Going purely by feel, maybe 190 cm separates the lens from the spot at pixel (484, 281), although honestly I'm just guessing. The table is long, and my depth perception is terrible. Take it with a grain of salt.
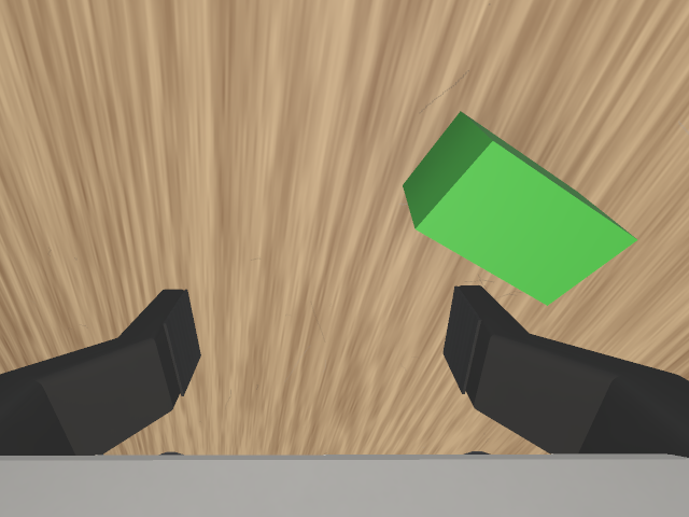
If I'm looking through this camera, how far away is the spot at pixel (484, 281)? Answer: 19.2 cm
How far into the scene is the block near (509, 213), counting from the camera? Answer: 12.5 cm
